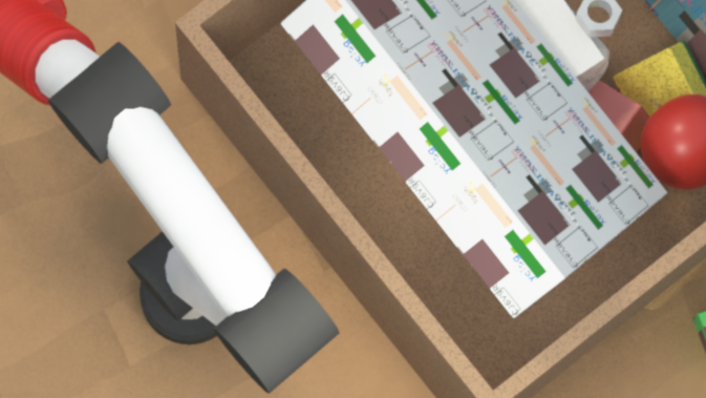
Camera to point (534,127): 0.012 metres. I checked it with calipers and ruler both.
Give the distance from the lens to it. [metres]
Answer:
It looks closer to 2.74 metres, so I'd double-check that 0.012 metres.
